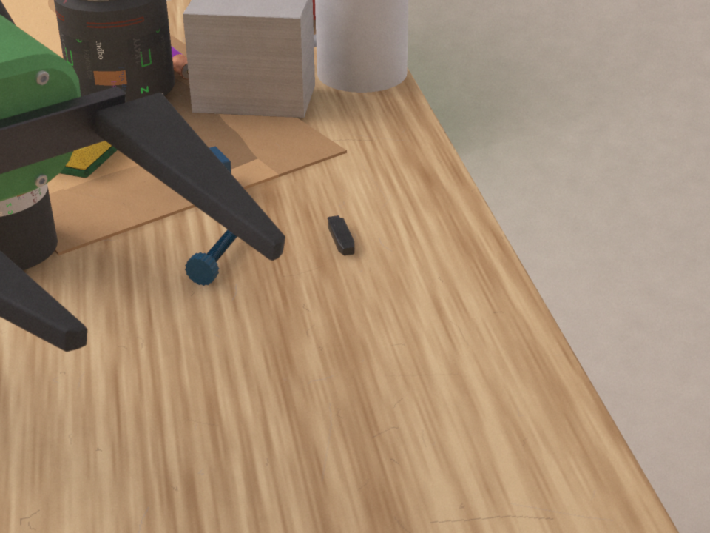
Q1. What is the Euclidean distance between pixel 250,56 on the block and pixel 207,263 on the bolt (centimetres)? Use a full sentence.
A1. From pixel 250,56 on the block to pixel 207,263 on the bolt it is 22 centimetres.

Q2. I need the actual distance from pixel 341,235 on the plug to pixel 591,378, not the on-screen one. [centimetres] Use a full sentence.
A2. Going straight from pixel 341,235 on the plug to pixel 591,378 covers 125 centimetres.

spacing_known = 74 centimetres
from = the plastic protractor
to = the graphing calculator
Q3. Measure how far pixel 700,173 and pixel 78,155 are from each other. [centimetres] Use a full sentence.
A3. The distance from pixel 700,173 to pixel 78,155 is 190 centimetres.

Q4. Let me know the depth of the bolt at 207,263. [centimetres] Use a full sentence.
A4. The depth of the bolt at 207,263 is 68 centimetres.

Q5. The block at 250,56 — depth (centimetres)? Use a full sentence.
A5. Measured from the camera, the block at 250,56 is 84 centimetres away.

